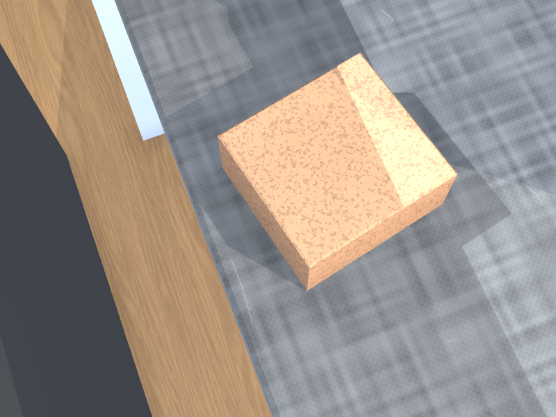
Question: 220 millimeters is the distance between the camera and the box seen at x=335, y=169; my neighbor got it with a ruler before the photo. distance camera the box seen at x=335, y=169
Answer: The depth is 220 millimeters.

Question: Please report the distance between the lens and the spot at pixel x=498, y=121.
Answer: The depth is 251 millimeters.

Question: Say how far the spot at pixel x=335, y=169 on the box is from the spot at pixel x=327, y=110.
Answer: I get 18 millimeters.

